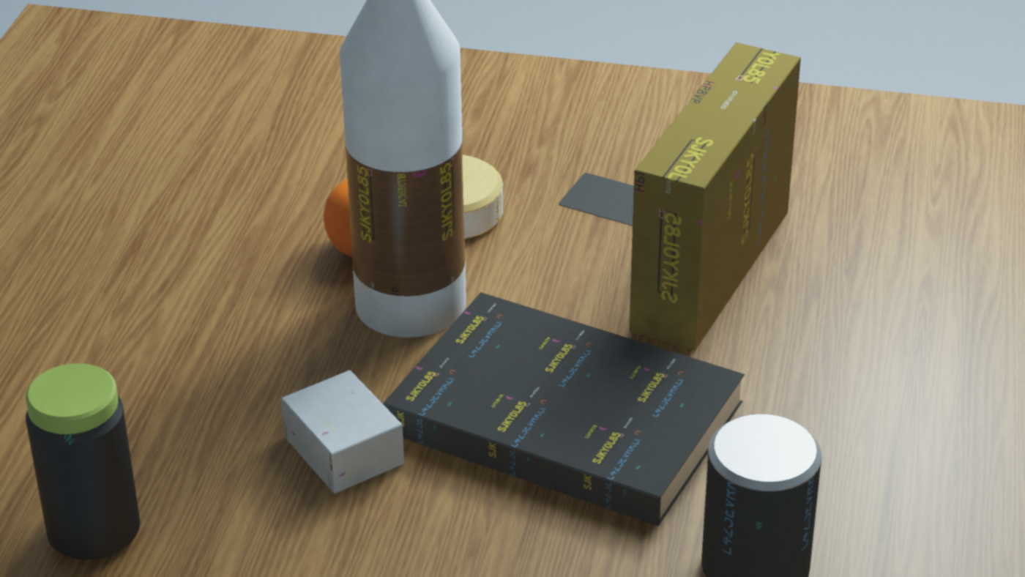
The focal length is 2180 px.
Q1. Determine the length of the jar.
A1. About 0.14 m.

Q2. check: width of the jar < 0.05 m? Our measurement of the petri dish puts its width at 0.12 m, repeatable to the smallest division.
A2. No.

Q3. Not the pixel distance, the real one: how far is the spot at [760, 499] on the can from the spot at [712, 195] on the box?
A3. About 0.29 m.

